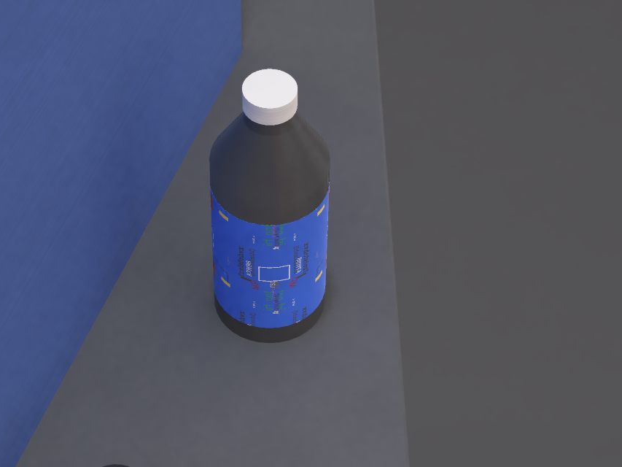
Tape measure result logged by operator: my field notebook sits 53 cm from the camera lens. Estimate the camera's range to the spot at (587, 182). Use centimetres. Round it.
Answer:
Approximately 227 cm.
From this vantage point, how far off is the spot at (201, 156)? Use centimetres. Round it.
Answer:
119 cm from the camera.
